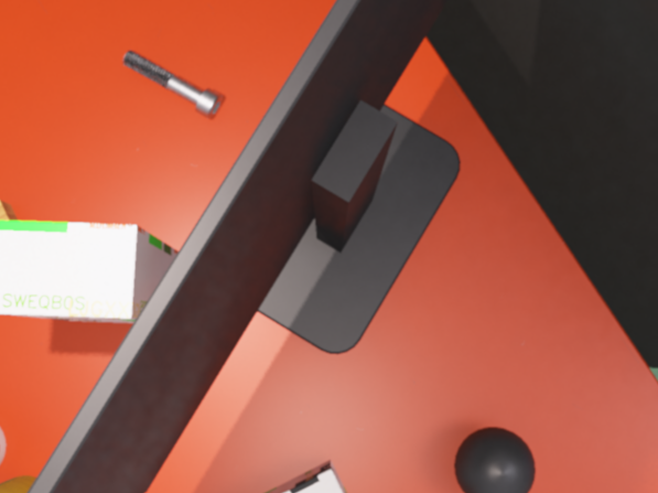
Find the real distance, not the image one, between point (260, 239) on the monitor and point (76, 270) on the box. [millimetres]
Estimated: 191 millimetres.
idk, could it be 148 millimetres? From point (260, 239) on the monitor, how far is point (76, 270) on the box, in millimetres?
I'd say 191 millimetres.
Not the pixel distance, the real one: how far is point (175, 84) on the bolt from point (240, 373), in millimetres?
Just about 265 millimetres.
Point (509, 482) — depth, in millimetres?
Point (509, 482) sits about 675 millimetres away.
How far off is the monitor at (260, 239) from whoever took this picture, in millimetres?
440 millimetres or so.
